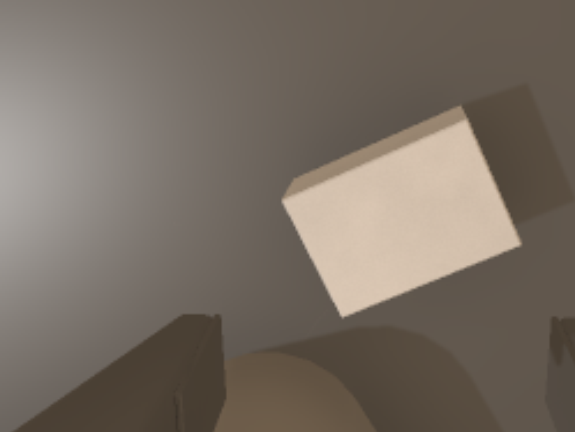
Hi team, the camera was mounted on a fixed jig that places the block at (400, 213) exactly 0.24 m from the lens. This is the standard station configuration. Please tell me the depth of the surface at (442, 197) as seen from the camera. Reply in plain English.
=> That's 0.235 m.
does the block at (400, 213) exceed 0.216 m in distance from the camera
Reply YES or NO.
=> YES
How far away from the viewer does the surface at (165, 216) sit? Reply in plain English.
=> Depth: 0.289 m.
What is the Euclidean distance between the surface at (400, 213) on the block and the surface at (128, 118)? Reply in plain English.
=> I get 0.118 m.
